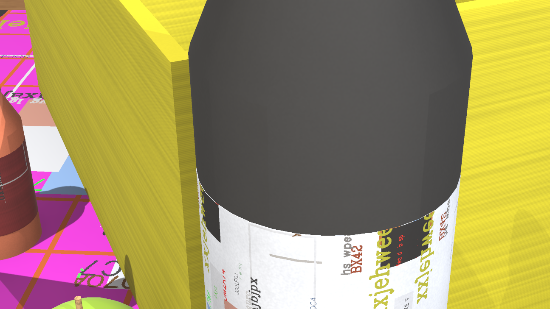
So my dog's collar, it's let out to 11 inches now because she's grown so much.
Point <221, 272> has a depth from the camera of 9.5 inches.
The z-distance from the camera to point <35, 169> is 21.5 inches.
